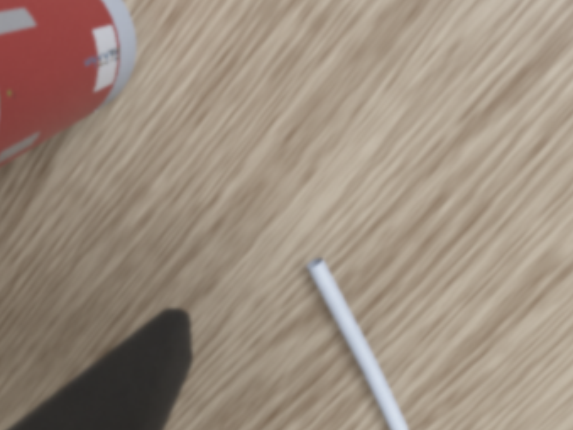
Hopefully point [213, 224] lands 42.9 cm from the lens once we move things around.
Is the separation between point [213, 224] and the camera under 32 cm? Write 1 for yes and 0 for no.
1

